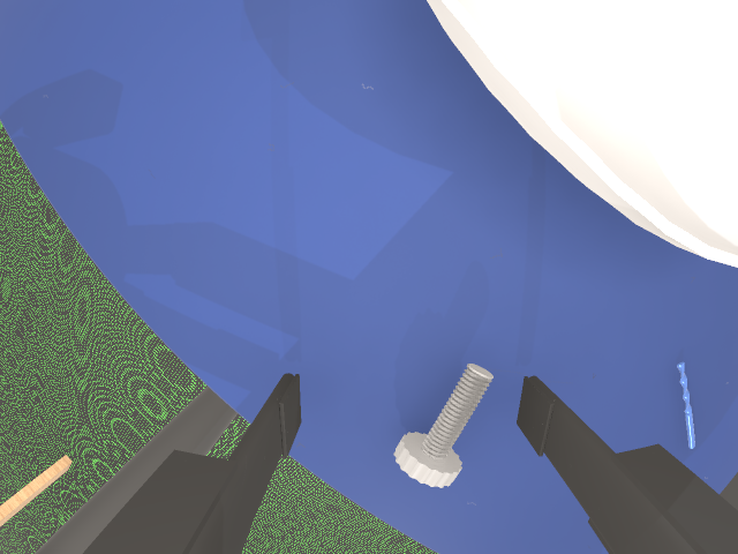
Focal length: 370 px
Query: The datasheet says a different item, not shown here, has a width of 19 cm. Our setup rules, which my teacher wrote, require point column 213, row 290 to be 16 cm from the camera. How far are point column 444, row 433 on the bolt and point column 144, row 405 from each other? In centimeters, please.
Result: I'd say 122cm.
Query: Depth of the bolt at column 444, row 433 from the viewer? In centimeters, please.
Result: 11.4cm, roughly.
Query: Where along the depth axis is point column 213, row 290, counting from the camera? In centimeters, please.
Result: Maybe 12.7cm.
